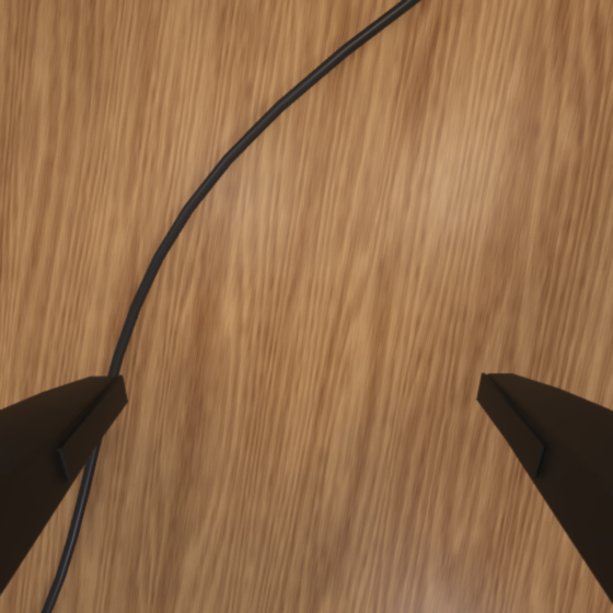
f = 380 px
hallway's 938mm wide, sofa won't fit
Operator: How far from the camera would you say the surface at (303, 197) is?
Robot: 165mm
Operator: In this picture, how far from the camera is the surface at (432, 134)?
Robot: 161mm
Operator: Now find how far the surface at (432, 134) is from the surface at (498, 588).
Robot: 204mm
